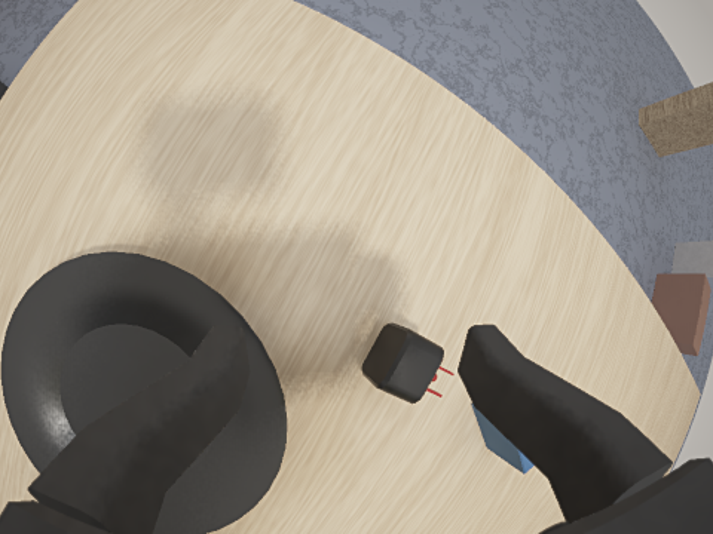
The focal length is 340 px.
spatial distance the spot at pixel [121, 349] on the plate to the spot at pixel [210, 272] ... 6.3 cm
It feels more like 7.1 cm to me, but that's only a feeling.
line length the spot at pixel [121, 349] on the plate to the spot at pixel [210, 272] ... 6.3 cm
